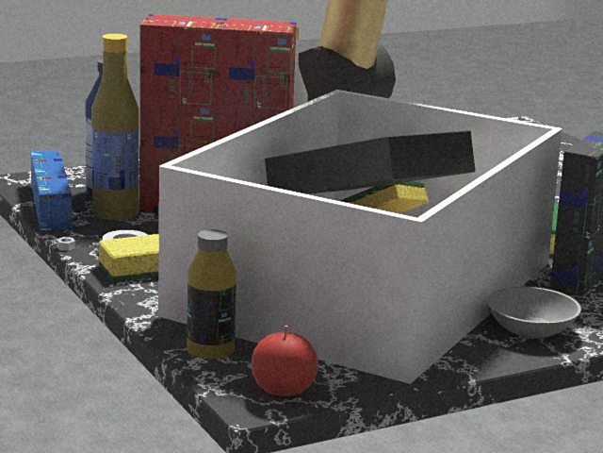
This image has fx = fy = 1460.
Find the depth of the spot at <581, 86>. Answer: ~6.14 m
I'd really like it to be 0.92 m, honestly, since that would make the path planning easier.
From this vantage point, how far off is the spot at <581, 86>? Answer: ~6.14 m
